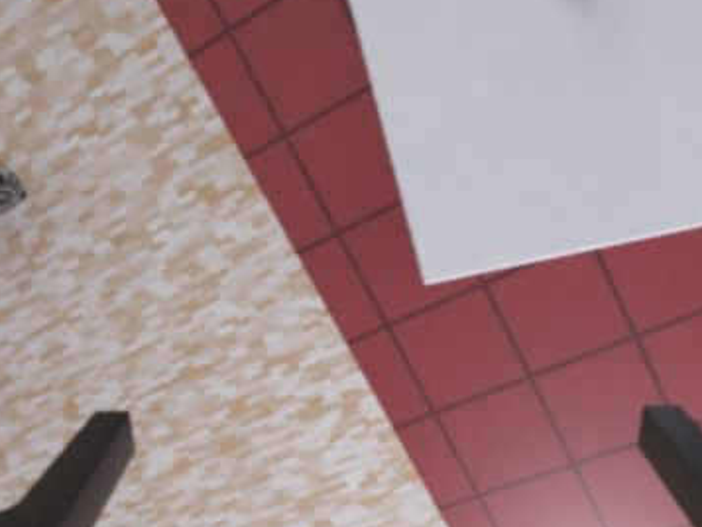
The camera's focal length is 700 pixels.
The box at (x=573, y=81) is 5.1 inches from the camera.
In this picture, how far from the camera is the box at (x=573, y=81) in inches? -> 5.1 inches
